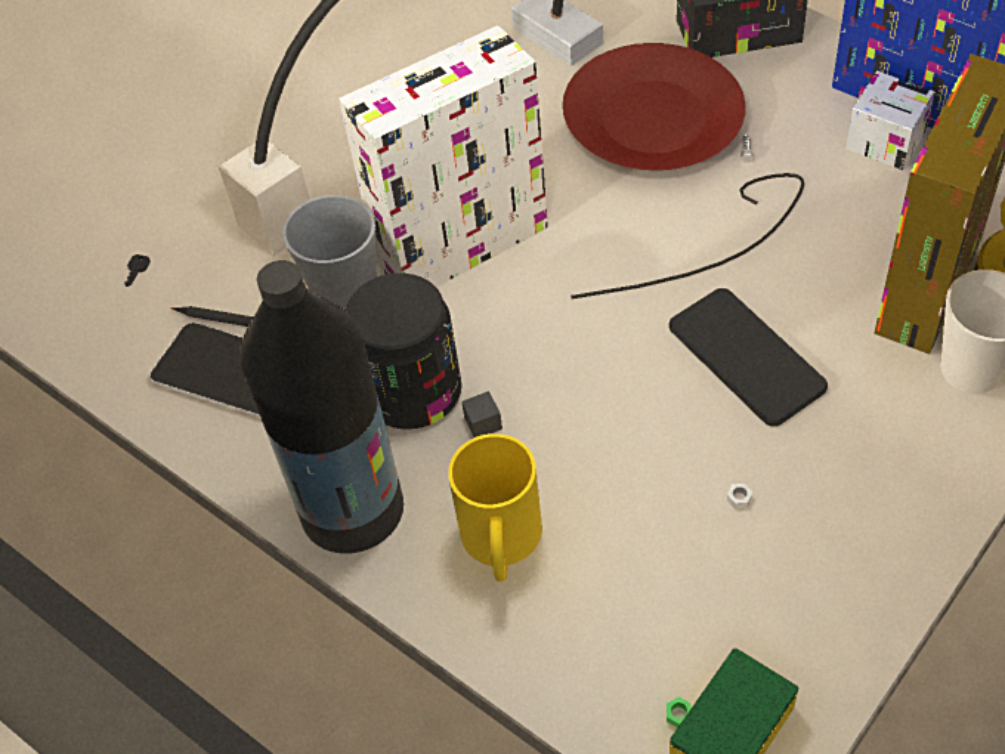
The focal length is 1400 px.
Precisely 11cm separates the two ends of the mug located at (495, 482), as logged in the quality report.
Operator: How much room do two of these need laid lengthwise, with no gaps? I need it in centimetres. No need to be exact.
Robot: 22cm.
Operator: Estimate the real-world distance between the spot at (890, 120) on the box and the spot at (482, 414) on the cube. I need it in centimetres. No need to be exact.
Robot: About 51cm.
